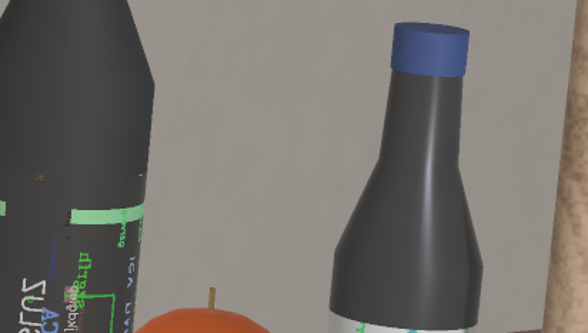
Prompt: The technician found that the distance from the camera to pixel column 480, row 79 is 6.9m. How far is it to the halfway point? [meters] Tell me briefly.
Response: That comes to 3.45m.

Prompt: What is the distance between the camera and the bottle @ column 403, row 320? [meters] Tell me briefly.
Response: 1.81m from the camera.

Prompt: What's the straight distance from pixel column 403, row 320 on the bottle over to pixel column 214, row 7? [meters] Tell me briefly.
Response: I get 4.69m.

